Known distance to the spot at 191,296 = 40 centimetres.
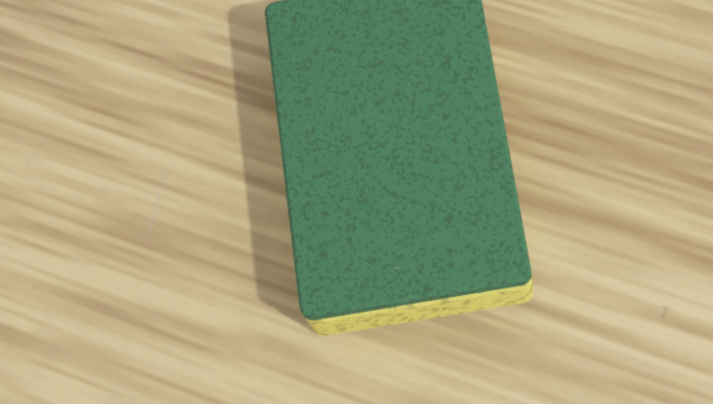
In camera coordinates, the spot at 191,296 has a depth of 40 centimetres.
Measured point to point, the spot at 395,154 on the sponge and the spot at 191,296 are 8 centimetres apart.
